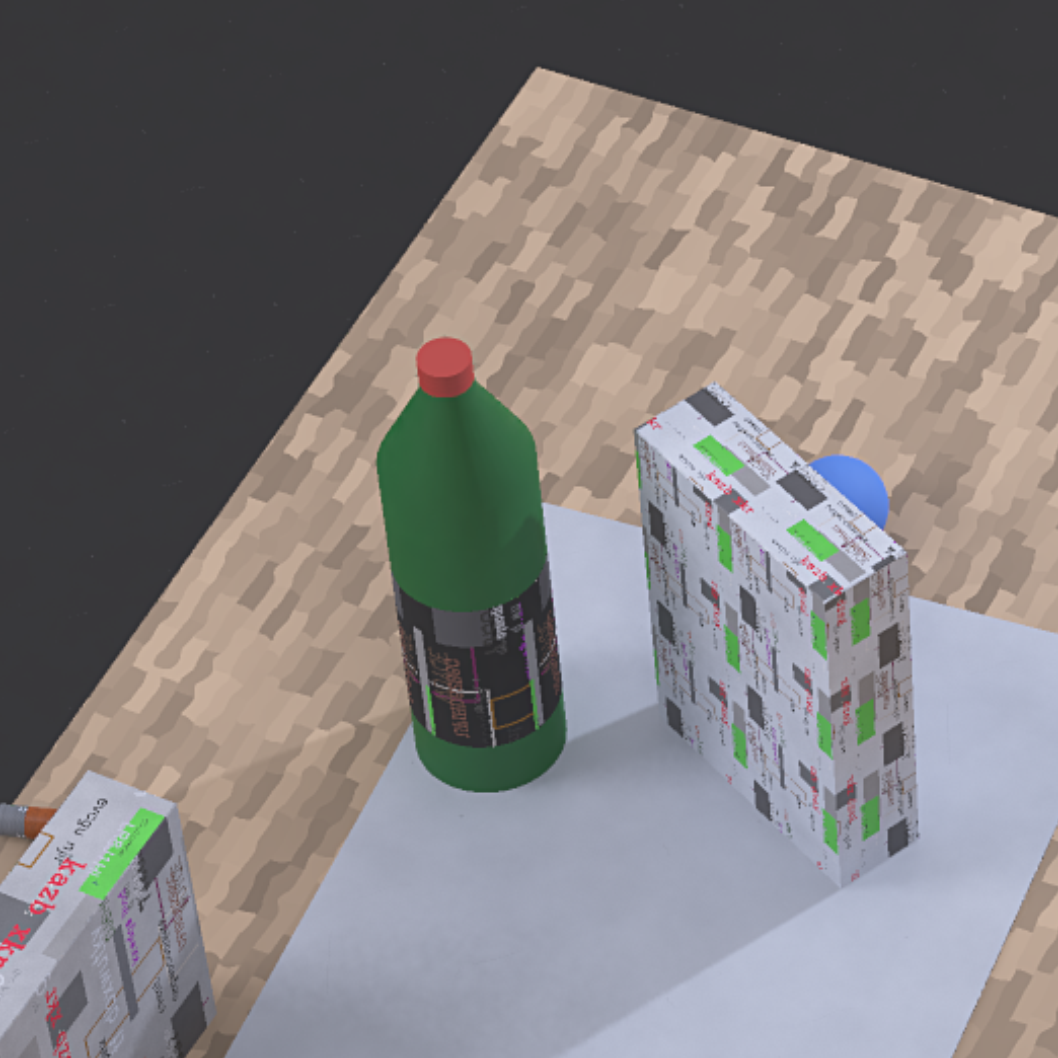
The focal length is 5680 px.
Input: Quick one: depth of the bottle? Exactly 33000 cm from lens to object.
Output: 33000 cm can't be right. It looks like about 312 cm.
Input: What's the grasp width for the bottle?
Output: That'd be about 8 cm.
